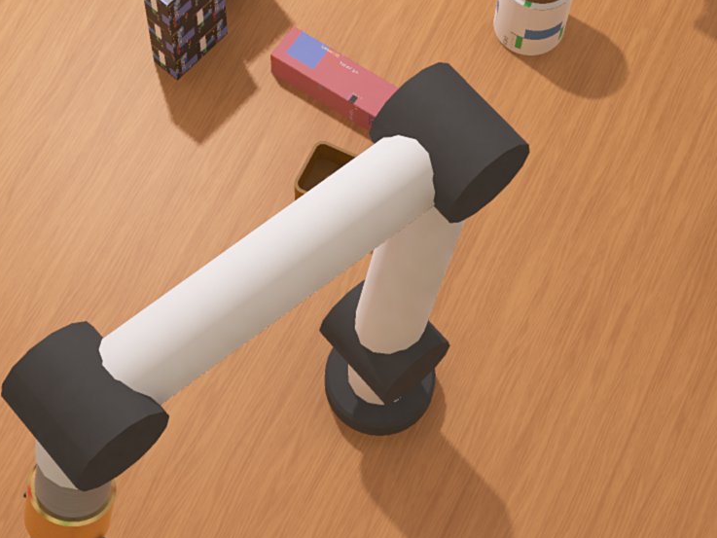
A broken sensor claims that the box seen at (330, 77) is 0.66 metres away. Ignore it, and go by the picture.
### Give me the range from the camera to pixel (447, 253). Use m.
~1.54 metres

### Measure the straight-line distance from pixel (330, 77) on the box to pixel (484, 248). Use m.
~0.26 metres

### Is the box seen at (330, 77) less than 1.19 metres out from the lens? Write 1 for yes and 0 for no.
0

